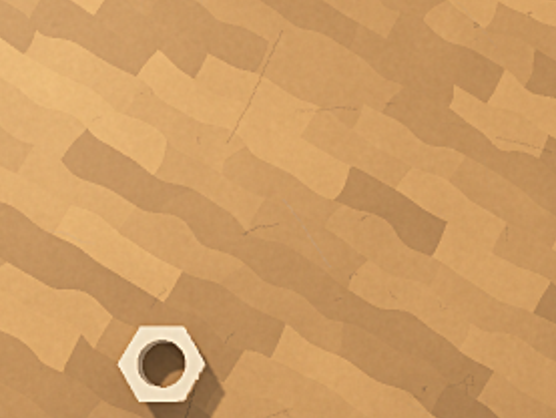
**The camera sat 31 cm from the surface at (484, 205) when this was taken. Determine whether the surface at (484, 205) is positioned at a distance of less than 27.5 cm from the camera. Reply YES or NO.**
NO

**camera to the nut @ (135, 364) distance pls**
26.1 cm

